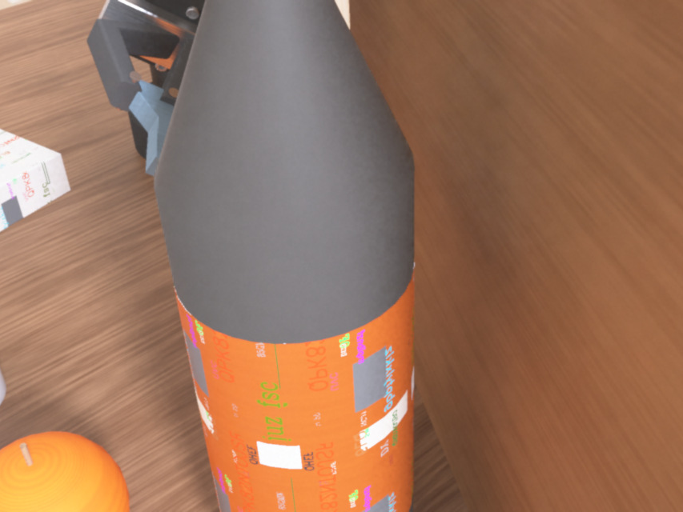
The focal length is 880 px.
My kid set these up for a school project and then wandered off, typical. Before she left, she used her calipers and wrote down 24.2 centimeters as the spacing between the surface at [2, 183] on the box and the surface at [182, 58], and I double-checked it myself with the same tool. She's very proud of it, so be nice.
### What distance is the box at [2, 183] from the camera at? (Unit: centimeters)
Approx. 49.5 centimeters

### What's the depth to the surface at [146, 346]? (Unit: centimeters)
Approx. 42 centimeters

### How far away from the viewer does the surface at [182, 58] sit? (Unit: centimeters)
Approx. 29.7 centimeters

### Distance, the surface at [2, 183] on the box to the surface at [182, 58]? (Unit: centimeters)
24.2 centimeters

